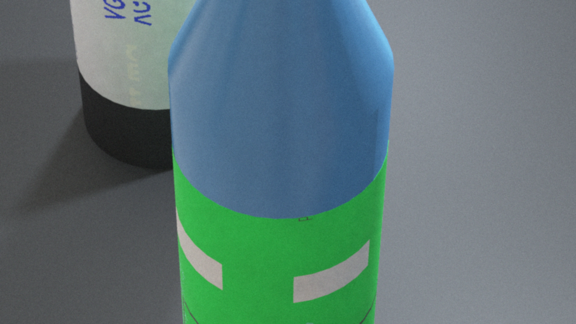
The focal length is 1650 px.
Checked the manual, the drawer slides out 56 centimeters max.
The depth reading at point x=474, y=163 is 78 centimeters.
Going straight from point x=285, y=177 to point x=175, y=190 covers 6 centimeters.
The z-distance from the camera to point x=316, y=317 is 60 centimeters.
